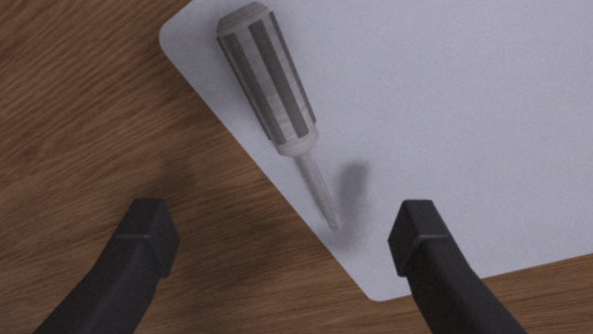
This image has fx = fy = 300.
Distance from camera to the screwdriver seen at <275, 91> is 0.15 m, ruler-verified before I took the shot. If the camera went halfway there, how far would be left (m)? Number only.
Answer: 0.075
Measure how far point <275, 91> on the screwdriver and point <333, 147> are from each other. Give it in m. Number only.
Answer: 0.065
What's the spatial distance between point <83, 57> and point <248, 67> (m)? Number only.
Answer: 0.113
